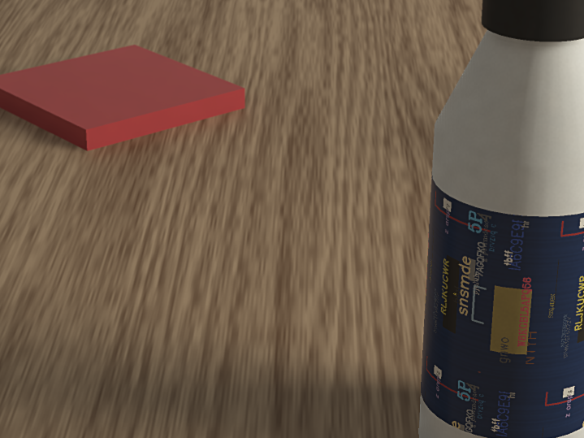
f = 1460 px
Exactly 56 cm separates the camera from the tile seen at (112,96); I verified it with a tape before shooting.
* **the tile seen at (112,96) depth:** 56 cm.
